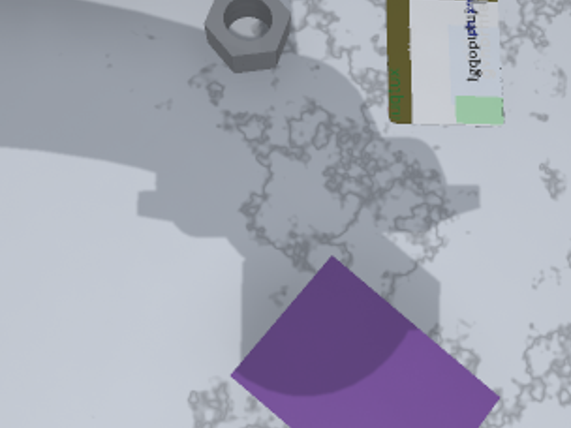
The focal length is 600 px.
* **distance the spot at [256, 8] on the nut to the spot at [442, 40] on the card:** 8.6 centimeters
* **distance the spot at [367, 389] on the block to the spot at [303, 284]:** 8.2 centimeters
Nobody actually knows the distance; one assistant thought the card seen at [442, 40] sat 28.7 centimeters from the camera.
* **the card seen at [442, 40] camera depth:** 27.9 centimeters
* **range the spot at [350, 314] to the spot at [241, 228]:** 8.9 centimeters
